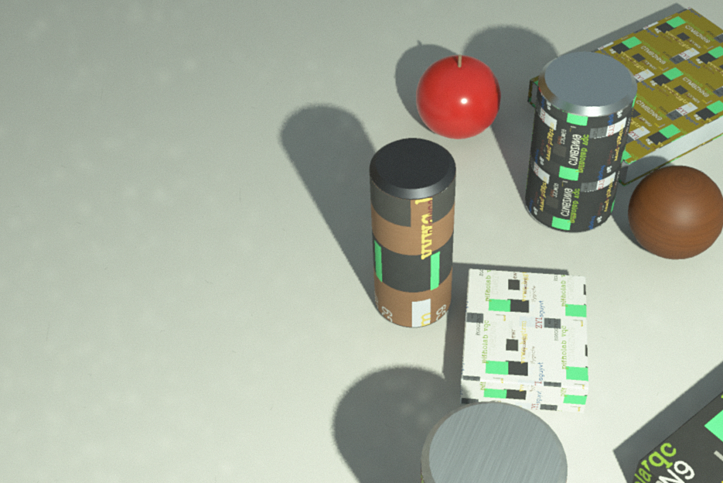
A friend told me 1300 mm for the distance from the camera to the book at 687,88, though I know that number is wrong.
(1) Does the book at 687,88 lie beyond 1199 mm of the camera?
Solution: no
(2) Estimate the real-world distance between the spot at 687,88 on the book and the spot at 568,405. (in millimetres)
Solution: 315
